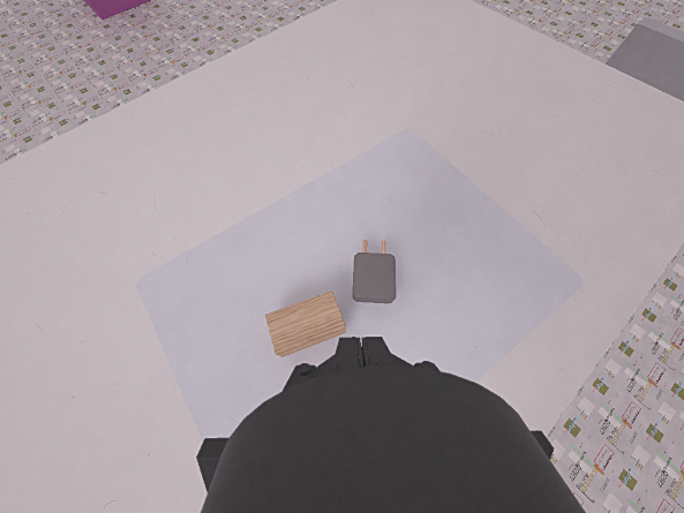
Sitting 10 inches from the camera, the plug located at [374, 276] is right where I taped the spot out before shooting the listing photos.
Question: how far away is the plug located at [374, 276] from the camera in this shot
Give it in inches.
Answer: 10 inches from the camera.

